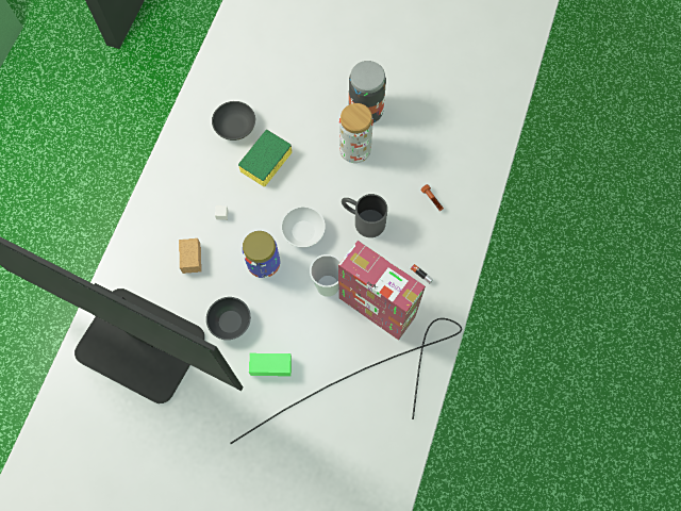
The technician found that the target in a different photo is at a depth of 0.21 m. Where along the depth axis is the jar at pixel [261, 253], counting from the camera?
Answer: About 1.49 m.
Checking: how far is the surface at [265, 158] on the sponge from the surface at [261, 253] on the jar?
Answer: About 0.25 m apart.
